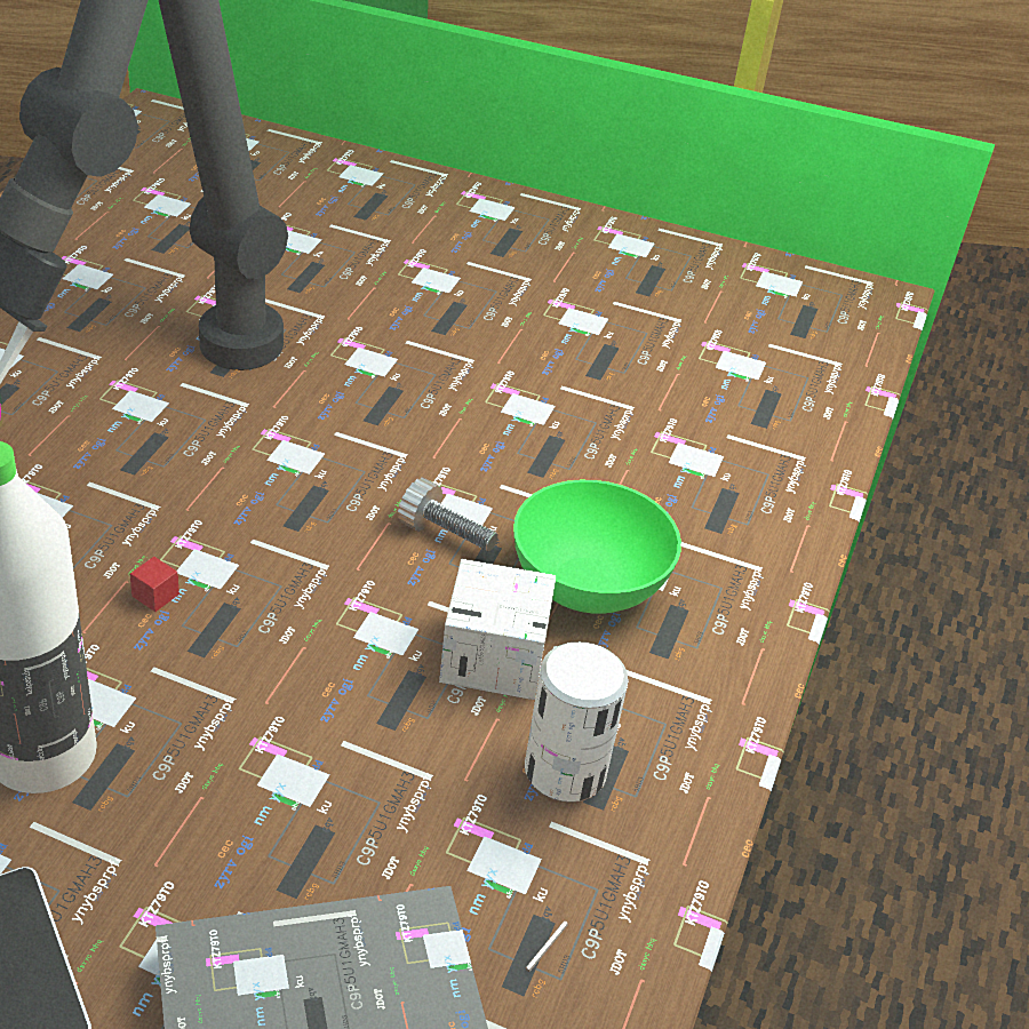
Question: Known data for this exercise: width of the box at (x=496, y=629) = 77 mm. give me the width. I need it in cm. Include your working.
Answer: True size = 7.7 cm (your figure)
So the width is 7.7 cm.
